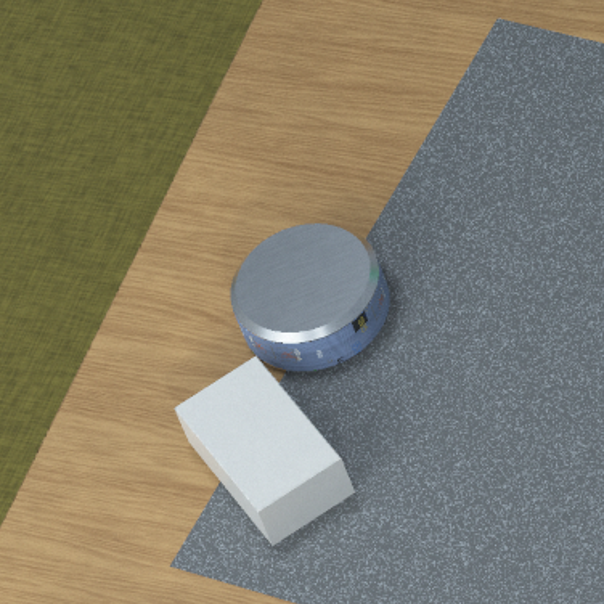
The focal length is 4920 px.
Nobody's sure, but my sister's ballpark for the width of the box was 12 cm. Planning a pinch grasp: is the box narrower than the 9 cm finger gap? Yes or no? yes
